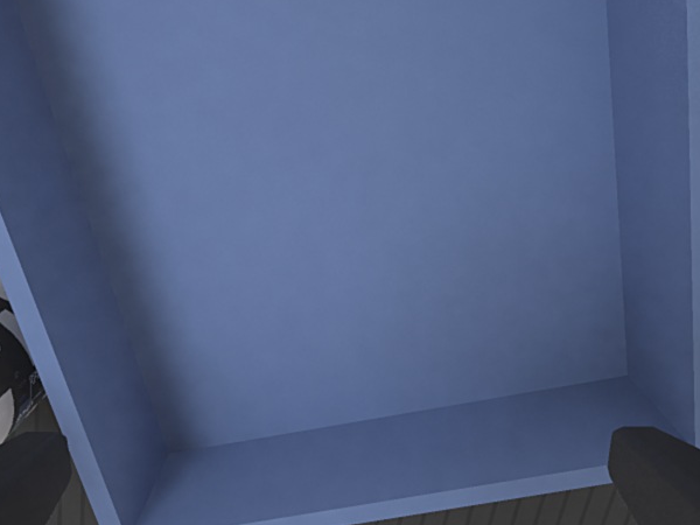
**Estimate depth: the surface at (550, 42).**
21.9 centimetres

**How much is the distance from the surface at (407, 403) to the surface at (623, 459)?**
17.7 centimetres

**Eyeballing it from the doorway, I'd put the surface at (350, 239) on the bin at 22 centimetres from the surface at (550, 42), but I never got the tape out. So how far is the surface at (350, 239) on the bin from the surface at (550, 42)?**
10.3 centimetres

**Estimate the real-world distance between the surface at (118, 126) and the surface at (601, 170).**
18.4 centimetres

